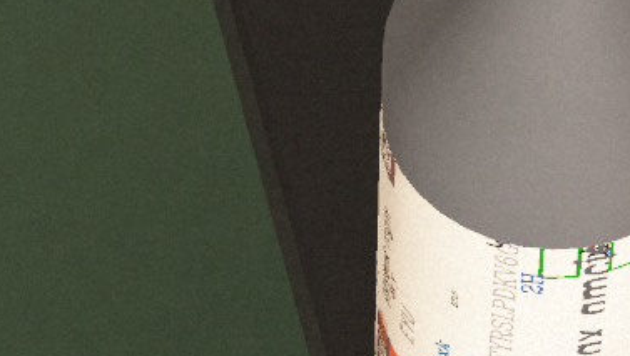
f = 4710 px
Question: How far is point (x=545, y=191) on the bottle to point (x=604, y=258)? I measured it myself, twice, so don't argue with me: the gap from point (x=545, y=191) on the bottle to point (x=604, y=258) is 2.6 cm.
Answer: It comes to 2.6 cm.

